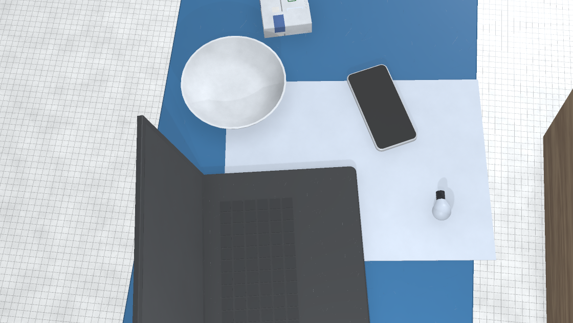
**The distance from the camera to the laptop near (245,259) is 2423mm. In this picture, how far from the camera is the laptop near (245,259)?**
The camera is 2423mm from the laptop near (245,259).

